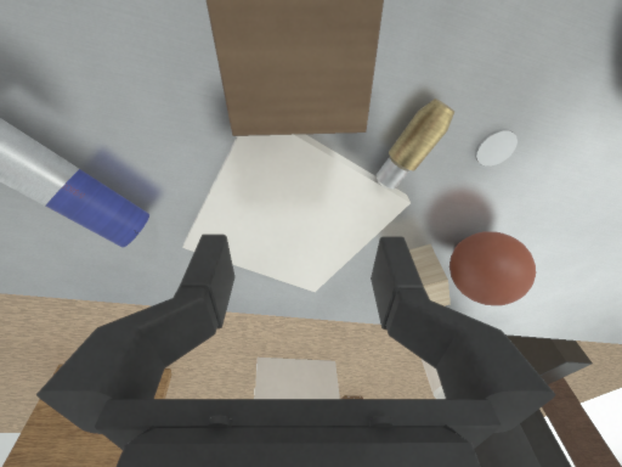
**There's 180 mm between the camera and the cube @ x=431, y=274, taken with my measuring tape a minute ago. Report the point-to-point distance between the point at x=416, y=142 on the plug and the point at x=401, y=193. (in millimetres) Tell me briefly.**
Straight line: 38 mm.

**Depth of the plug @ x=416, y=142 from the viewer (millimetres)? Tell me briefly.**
The camera is 128 mm from the plug @ x=416, y=142.

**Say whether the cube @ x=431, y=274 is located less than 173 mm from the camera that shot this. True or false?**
false

